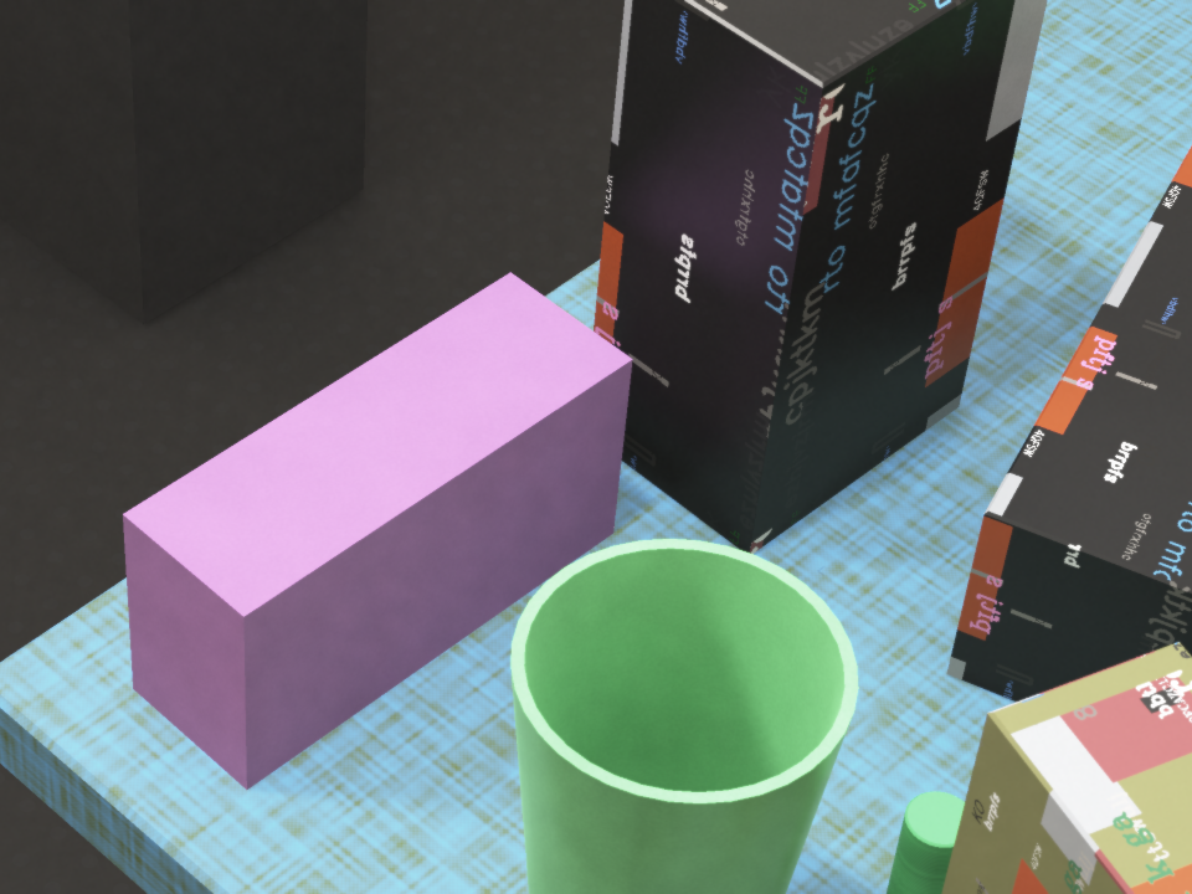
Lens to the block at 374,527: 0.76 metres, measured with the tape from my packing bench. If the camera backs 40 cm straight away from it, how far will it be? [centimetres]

116 cm

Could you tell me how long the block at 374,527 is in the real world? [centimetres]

15.7 cm

